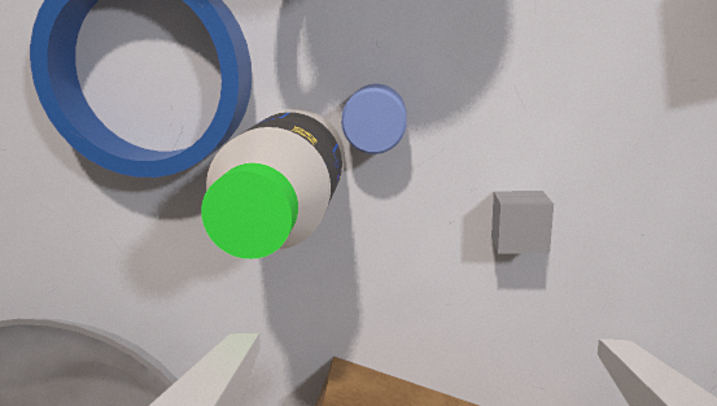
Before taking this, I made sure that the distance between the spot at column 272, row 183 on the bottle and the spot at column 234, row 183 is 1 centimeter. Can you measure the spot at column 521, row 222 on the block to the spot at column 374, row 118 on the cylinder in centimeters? 6.3
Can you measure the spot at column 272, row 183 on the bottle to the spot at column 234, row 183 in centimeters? 1
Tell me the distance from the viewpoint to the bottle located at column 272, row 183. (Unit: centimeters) 15.6
